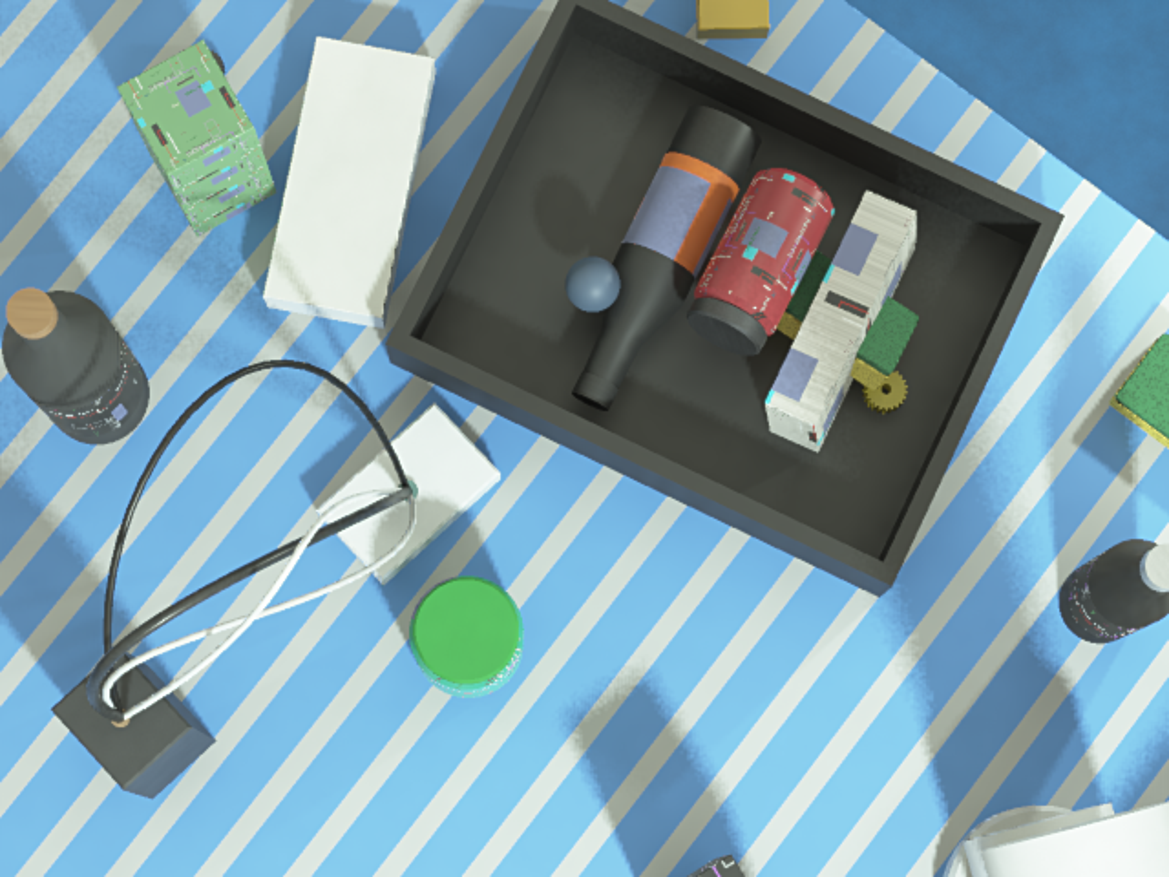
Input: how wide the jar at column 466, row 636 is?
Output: Just about 0.08 meters.
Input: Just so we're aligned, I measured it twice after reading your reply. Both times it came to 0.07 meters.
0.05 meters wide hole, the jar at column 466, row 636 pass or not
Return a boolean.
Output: False
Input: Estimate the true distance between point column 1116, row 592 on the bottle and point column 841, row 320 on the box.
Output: It comes to 0.25 meters.
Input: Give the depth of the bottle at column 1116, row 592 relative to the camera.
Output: The depth is 1.76 meters.
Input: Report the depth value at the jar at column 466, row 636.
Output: It's 1.79 meters away.
